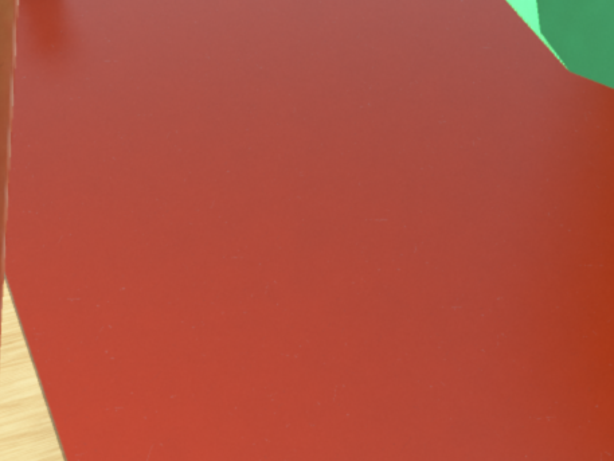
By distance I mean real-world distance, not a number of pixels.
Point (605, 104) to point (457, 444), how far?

4.1 ft.

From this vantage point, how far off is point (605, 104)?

8.6 ft.

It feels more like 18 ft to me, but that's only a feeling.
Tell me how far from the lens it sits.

8.6 ft.

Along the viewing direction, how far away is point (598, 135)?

8.2 ft.

